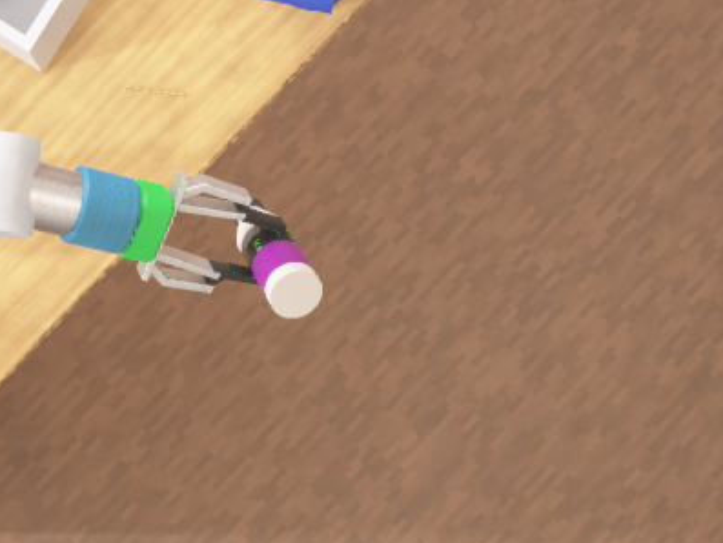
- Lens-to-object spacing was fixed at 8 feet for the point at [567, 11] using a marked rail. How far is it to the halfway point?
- 4 feet
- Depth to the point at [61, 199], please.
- roughly 4.1 feet
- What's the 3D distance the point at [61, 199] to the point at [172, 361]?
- roughly 3.7 feet
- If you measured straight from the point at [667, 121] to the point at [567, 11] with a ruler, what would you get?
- roughly 0.6 feet
